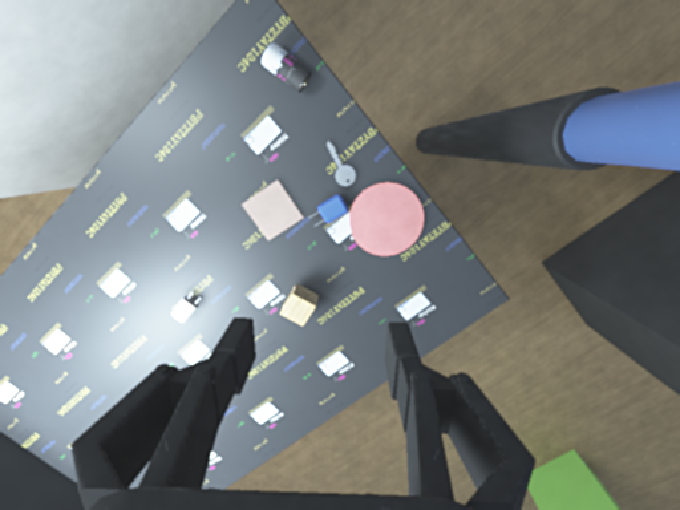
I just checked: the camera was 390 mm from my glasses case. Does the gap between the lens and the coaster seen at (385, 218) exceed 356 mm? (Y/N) Y.
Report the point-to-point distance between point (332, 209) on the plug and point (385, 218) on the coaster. 71 mm.
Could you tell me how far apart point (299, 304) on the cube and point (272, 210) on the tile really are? 130 mm.
